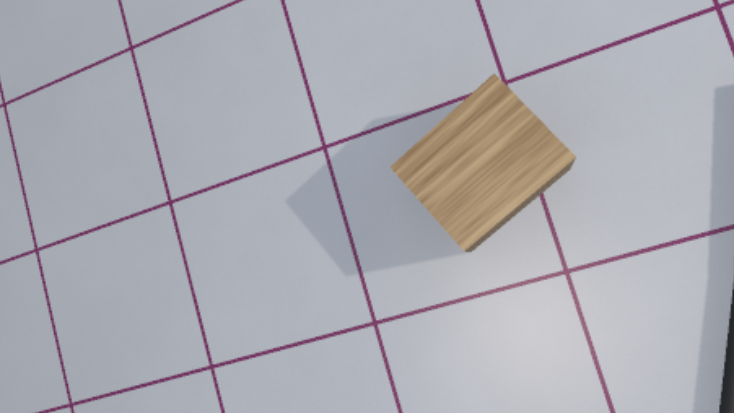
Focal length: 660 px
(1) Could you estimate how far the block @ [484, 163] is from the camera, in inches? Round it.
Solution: ~7 inches
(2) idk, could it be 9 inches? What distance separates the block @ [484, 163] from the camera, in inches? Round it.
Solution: ~7 inches
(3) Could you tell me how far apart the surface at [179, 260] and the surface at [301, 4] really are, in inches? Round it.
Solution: ~4 inches
